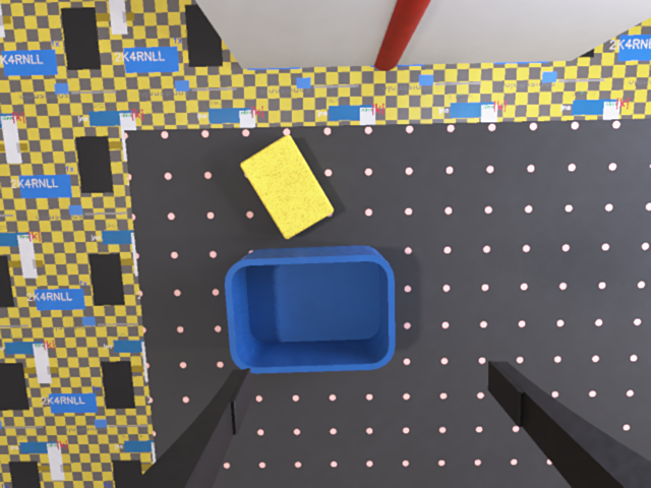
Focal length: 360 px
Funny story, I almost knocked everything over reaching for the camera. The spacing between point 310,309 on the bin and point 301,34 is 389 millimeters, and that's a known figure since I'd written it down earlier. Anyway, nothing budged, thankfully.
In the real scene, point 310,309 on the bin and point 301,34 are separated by 389 millimeters, point to point.
